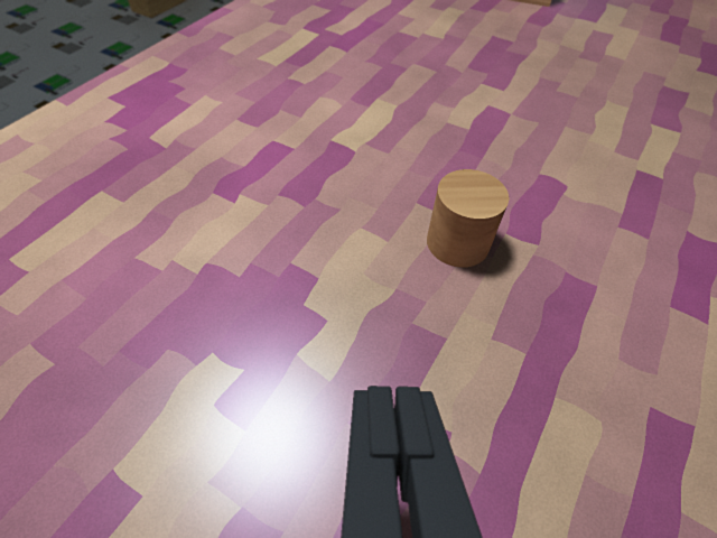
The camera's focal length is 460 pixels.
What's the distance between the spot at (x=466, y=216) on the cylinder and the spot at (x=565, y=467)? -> Around 0.084 m.
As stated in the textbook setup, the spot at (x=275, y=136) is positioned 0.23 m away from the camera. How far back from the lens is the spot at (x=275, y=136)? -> 0.23 m.
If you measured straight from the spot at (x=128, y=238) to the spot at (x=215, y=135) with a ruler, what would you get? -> Around 0.072 m.
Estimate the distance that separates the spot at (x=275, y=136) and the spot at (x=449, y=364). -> Around 0.144 m.
